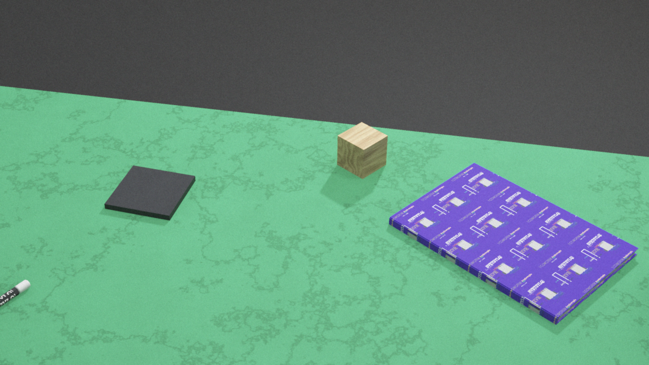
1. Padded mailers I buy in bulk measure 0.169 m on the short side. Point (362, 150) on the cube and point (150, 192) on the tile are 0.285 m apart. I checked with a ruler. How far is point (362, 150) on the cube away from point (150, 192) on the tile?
0.285 m, as you mentioned.
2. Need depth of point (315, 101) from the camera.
That's 2.961 m.
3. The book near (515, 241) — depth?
The camera is 1.201 m from the book near (515, 241).
